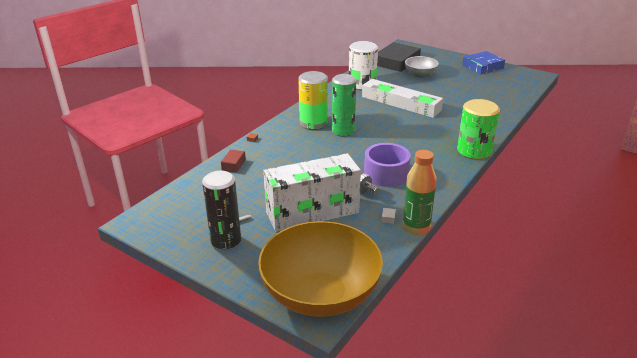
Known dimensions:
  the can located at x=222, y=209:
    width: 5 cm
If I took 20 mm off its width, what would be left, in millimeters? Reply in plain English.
That comes to 30 mm.
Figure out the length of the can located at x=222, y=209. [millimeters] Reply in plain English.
The true length of the can located at x=222, y=209, not its pixel size, is 136 mm.
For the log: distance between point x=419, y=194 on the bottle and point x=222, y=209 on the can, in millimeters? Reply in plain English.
Measured in 3D, the distance from point x=419, y=194 on the bottle to point x=222, y=209 on the can is 324 mm.
